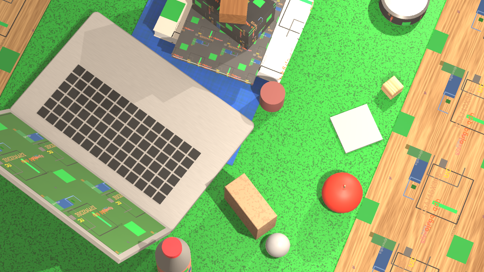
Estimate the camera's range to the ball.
roughly 1.88 m
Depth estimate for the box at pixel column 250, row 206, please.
roughly 1.87 m
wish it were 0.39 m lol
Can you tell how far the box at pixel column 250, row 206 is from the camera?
roughly 1.87 m
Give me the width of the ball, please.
roughly 0.04 m
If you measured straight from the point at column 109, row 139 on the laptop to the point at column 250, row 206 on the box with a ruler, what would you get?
roughly 0.27 m
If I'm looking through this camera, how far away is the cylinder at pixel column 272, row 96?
roughly 1.96 m
